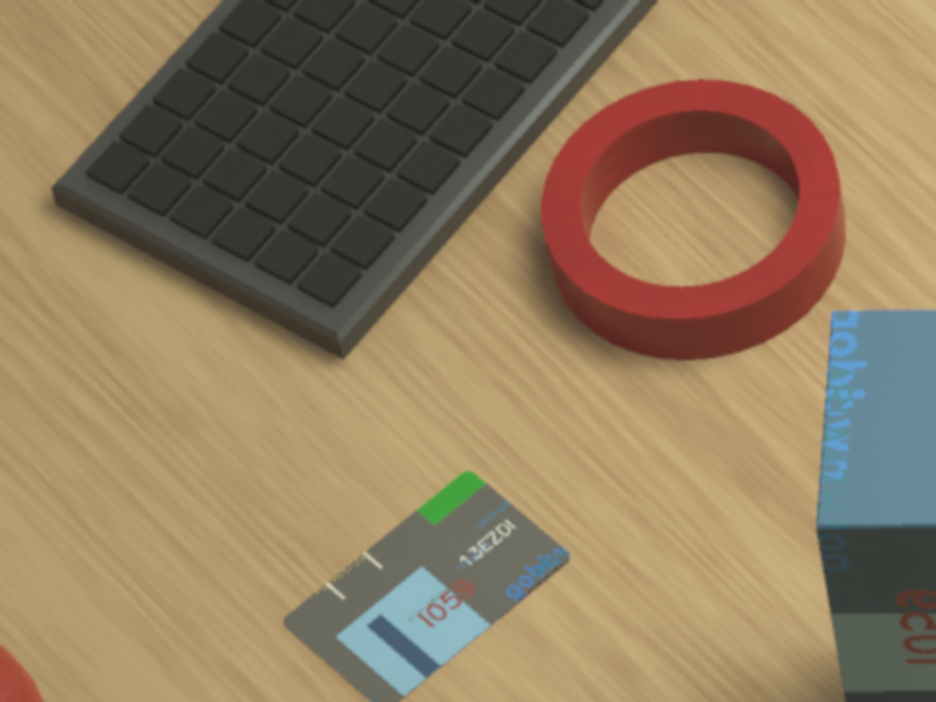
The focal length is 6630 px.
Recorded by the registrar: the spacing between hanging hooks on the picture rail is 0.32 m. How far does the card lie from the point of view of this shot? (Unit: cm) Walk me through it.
True span ≈ 8.4 cm
Endpoints: (333, 666), (519, 513)
Span in the image = √((519 - 333)² + (666 - 513)²) = 241 px
Distance = focal length × true span / span in the image = 6630 × 8.4 / 241 = 231.1 cm
